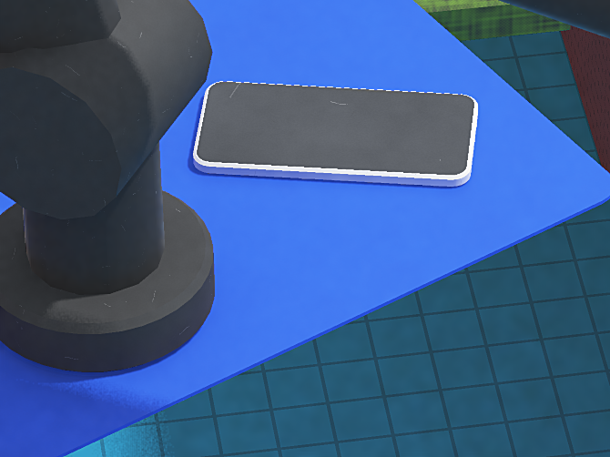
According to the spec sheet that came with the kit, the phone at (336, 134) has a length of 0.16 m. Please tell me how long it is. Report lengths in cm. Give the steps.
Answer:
True size ~ 16.0 cm, as given
Answer: 16.0 cm
